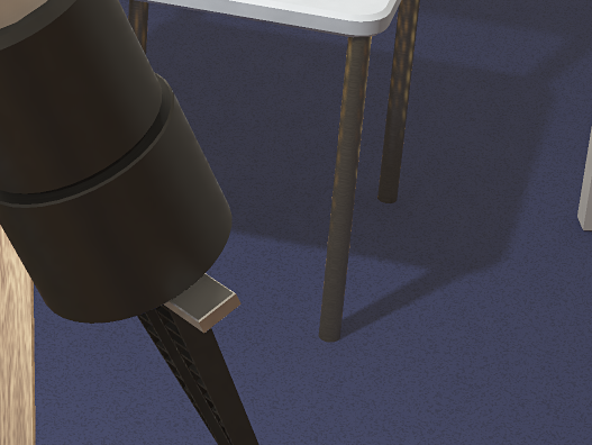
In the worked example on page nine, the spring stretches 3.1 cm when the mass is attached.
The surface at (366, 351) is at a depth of 294 cm.
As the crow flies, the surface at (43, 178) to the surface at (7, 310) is 85 cm.
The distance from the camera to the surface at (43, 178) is 78 cm.
